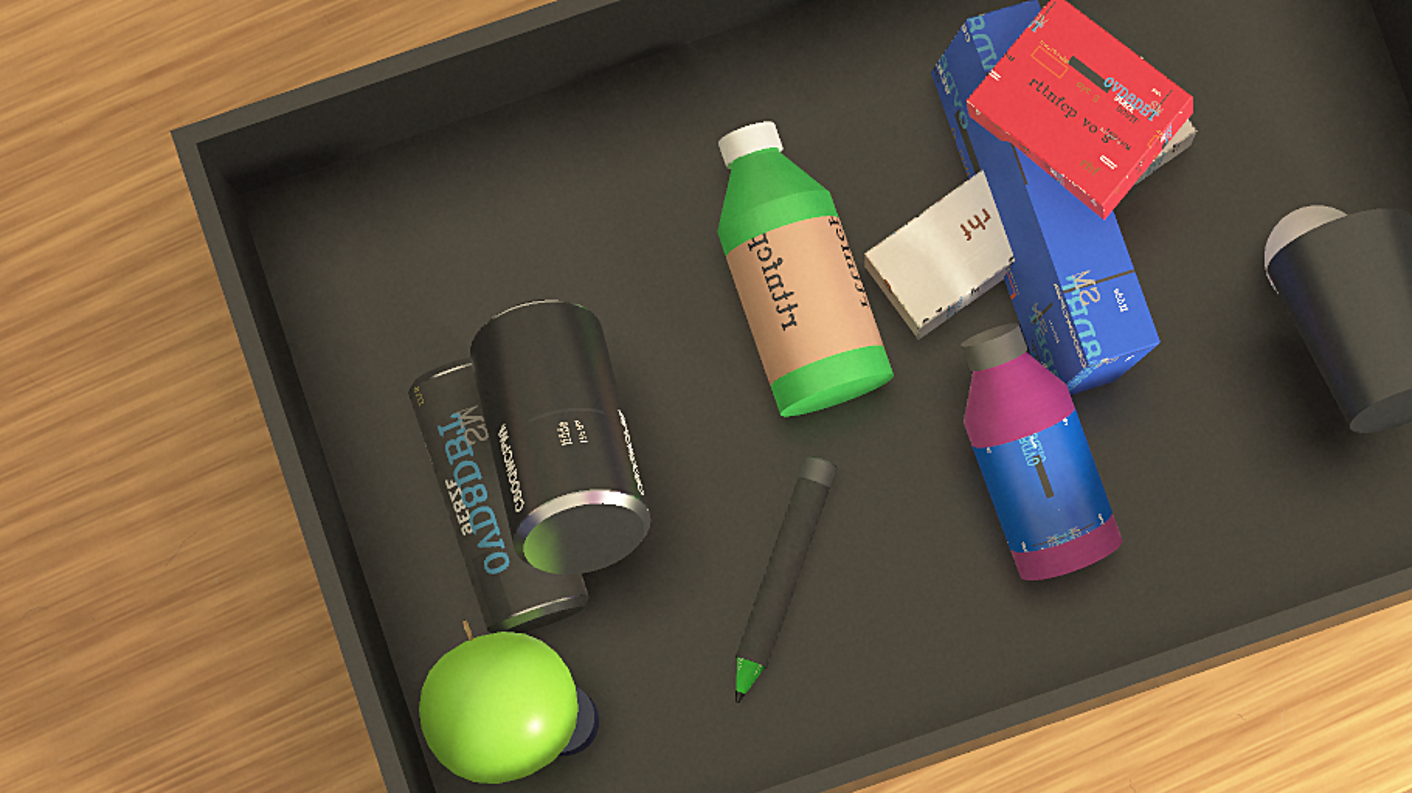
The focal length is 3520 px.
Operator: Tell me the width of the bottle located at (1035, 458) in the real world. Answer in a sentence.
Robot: For the bottle located at (1035, 458), the width is 0.05 metres.
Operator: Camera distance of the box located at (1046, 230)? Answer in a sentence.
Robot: Measured from the camera, the box located at (1046, 230) is 1.7 metres away.
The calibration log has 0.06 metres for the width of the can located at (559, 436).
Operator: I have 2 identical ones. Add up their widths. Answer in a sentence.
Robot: Going by the figure you gave, it's 0.12 metres.
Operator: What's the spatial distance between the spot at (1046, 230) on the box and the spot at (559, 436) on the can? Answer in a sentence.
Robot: The straight-line distance between the spot at (1046, 230) on the box and the spot at (559, 436) on the can is 0.24 metres.
